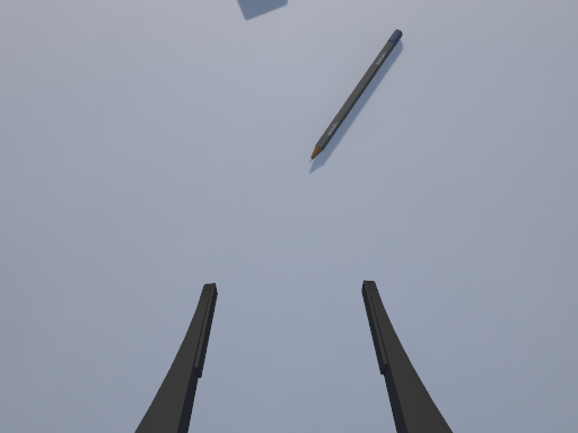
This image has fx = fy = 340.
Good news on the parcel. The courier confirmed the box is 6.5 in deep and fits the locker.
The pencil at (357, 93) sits 11 in from the camera.
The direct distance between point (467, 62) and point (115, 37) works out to 12 in.
